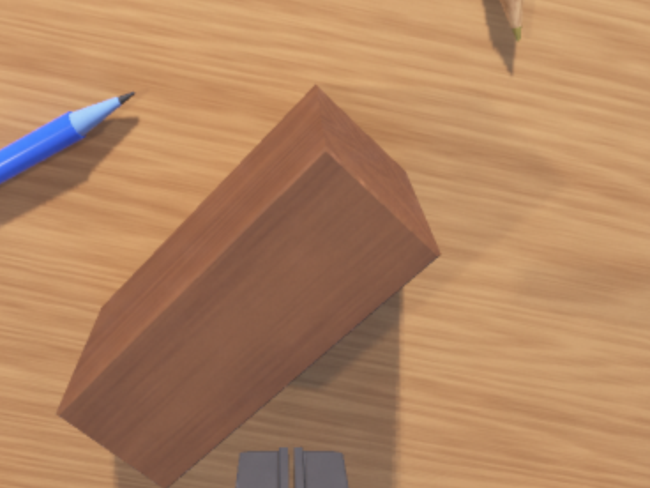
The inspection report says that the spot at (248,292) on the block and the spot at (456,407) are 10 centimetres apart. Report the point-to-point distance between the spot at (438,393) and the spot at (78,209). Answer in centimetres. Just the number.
11.4

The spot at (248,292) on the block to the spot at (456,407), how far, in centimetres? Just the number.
10

